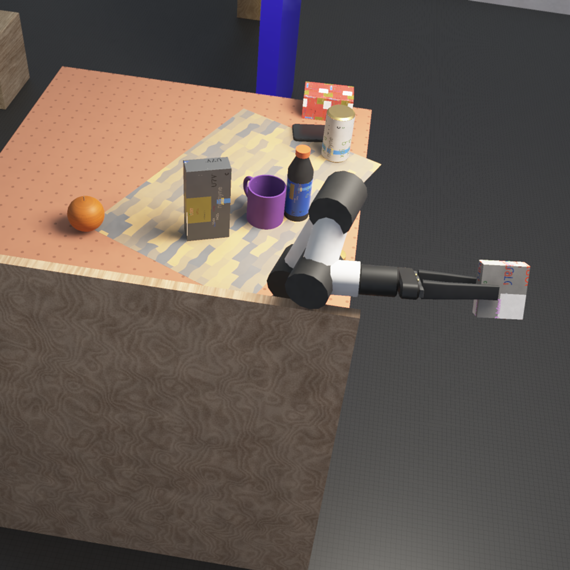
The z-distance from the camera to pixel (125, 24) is 3.9m.
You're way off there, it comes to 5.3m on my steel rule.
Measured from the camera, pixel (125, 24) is 5.3m away.
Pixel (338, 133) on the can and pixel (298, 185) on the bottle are 0.3m apart.
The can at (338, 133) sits 2.5m from the camera.
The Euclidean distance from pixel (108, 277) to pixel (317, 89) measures 1.2m.
